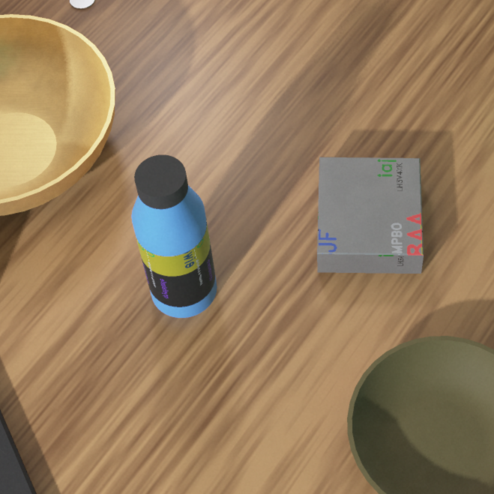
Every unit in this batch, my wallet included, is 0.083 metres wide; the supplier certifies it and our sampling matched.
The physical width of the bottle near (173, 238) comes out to 0.043 metres.
